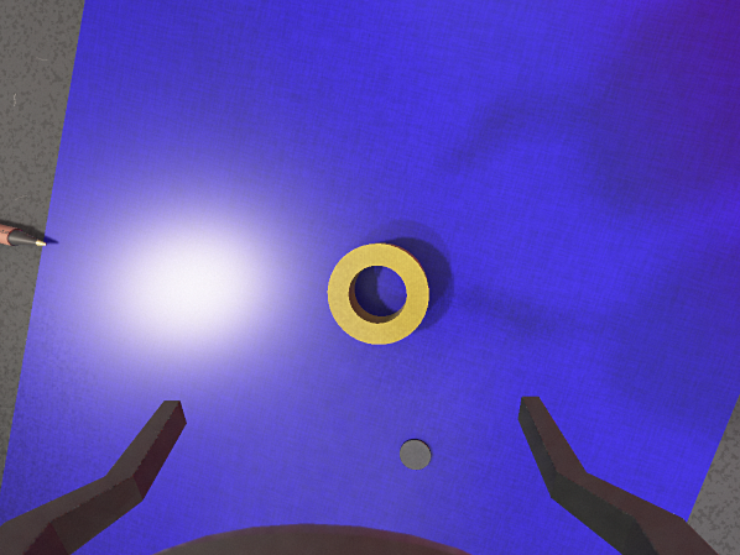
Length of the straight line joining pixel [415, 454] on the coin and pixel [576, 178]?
Around 18.3 cm, point to point.
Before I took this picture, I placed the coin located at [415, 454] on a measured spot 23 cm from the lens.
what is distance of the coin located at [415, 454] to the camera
That's given as 23 cm.
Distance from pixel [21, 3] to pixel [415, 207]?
Straight line: 26.1 cm.
